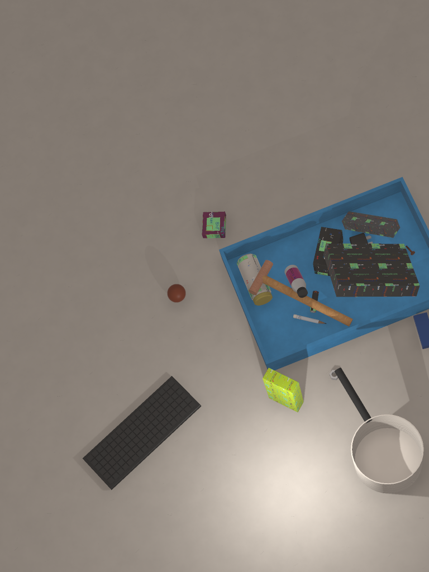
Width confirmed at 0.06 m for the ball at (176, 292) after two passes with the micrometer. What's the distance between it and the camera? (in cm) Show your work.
Real size = 6.0 cm (given)
Opposite edges: (170, 299), (183, 286)
Size in pixels = sqrt((183 - 170)**2 + (299 - 286)**2) = 18 px
Focal length ~ 1340 px
Depth = focal length * real size / size in pixels = 1340 * 6.0 / 18 = 446.7 cm
